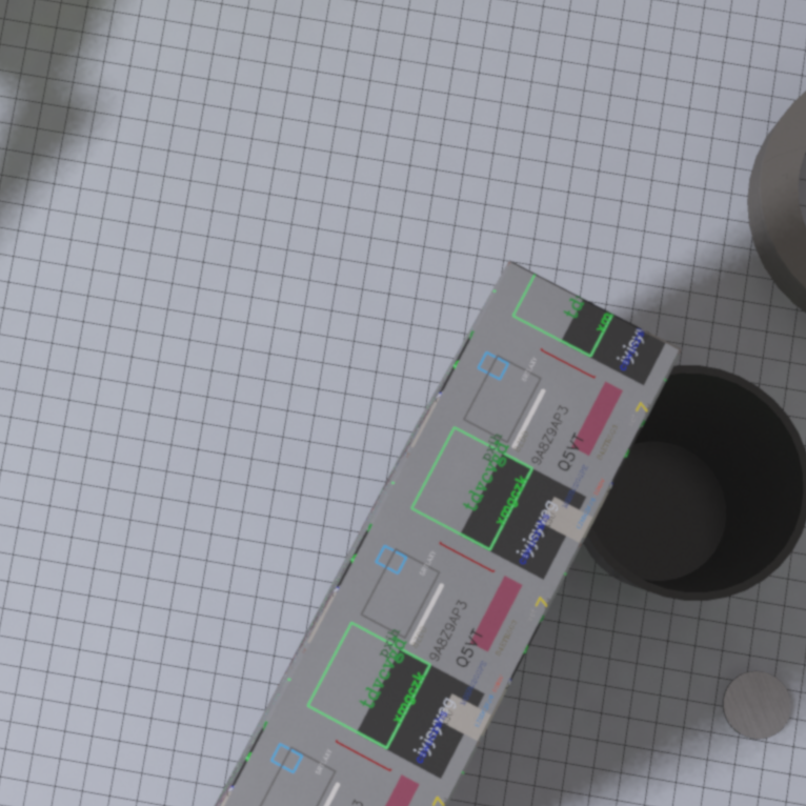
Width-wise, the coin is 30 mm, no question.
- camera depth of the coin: 1258 mm.
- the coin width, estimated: 30 mm.
